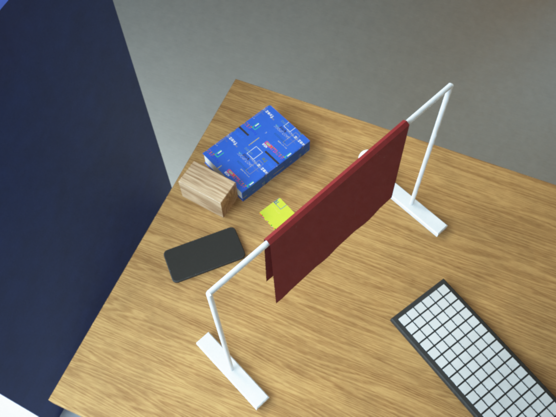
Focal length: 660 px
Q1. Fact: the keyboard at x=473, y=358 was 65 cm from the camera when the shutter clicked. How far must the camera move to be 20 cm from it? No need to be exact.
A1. 45 cm.

